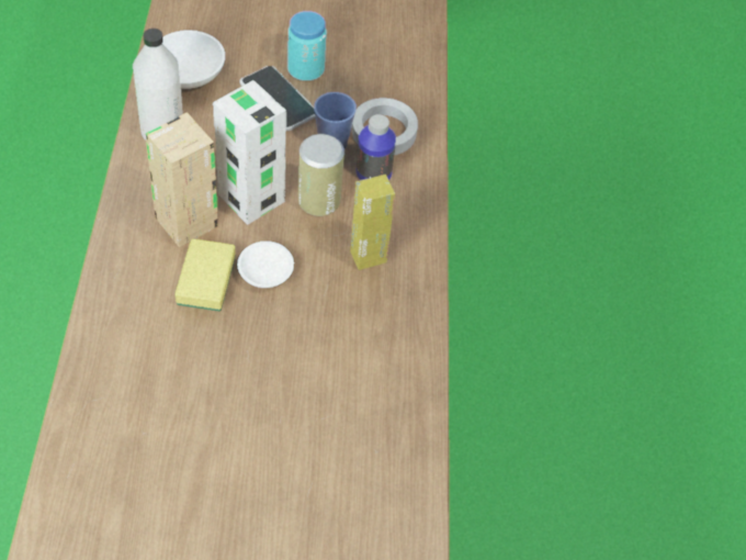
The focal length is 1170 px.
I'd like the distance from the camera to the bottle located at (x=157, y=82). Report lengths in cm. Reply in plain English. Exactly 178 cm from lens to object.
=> 178 cm, as you mentioned.
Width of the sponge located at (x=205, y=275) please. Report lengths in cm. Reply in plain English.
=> 7 cm wide.
